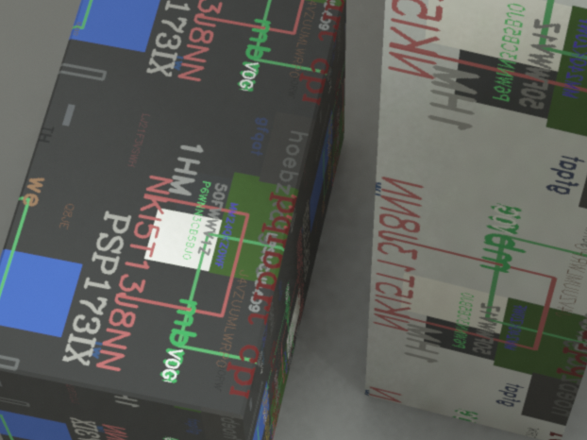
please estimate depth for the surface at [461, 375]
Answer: roughly 18.4 inches
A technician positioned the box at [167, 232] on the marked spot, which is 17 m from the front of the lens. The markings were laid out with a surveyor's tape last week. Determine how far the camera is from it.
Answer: 17 m can't be right. It looks like about 17.2 inches.
